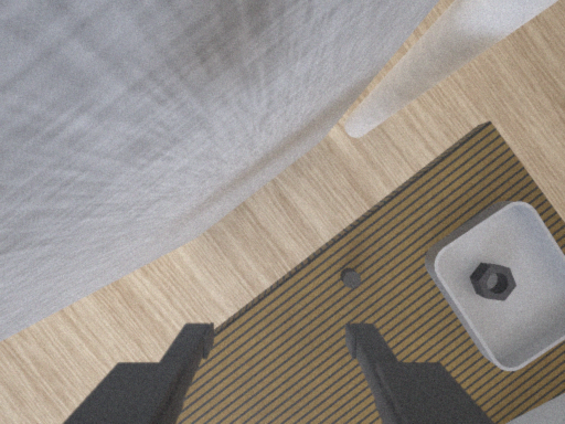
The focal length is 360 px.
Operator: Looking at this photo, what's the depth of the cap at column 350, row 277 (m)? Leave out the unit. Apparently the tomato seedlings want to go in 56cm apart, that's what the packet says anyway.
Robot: 0.413
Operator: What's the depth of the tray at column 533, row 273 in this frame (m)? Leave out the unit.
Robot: 0.436
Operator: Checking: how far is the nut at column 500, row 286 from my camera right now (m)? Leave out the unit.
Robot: 0.427
